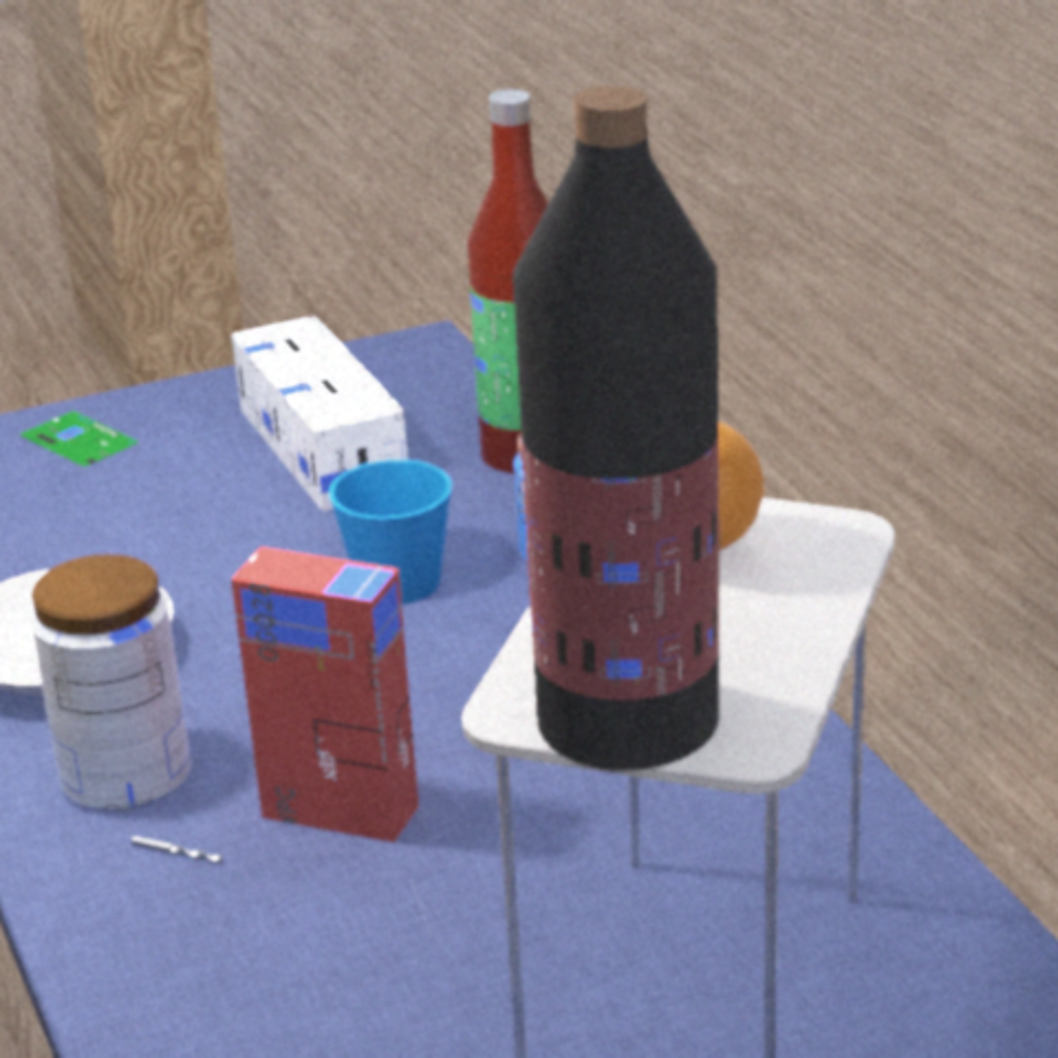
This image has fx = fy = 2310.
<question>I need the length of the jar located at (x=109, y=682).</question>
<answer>16.1cm</answer>
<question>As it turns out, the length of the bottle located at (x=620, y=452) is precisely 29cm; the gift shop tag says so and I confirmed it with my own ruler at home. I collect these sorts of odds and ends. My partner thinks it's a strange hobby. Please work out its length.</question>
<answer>29cm</answer>
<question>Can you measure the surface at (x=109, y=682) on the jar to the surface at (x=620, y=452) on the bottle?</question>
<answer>50.7cm</answer>
